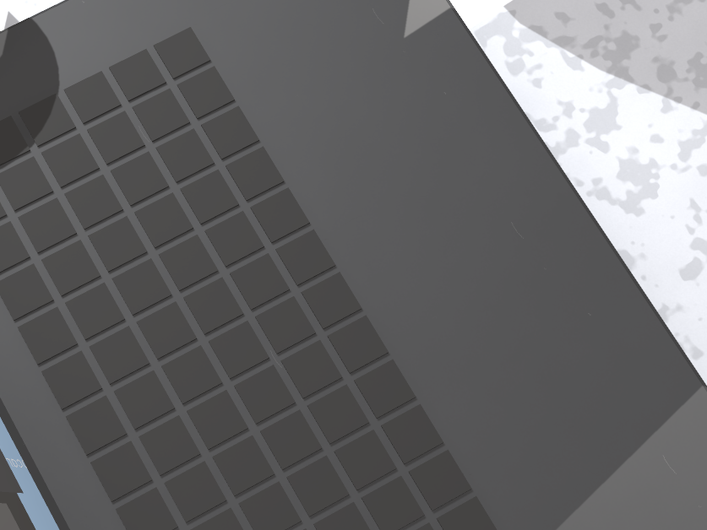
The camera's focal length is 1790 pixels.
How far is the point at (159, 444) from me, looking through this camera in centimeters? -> 62.3
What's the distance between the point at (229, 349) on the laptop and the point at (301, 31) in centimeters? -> 13
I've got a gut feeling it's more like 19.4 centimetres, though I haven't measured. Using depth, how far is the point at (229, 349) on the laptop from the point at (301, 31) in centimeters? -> 13
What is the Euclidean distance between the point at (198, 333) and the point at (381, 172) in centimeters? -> 9.2
